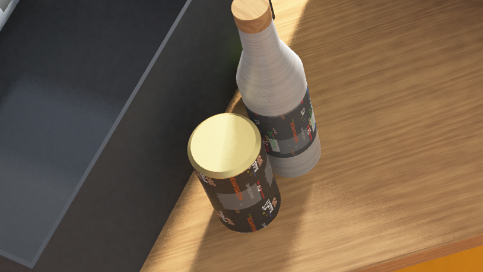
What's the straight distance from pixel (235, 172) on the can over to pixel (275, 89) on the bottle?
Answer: 7.8 centimeters.
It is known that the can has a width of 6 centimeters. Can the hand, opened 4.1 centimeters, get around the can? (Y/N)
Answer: N.
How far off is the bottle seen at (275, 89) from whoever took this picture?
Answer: 64.5 centimeters.
